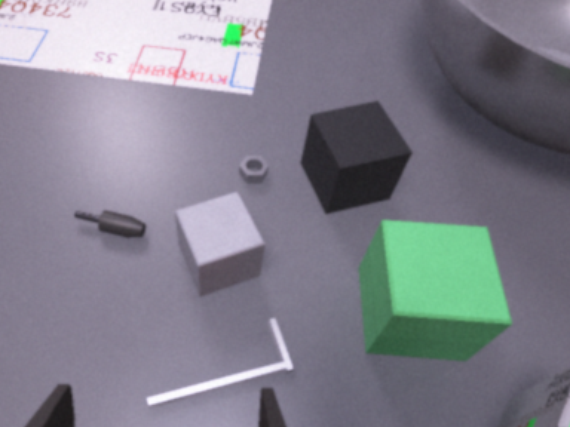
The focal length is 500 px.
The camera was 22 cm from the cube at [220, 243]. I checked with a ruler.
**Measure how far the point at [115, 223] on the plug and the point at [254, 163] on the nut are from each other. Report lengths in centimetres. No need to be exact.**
about 9 cm

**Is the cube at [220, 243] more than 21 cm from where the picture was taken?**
yep

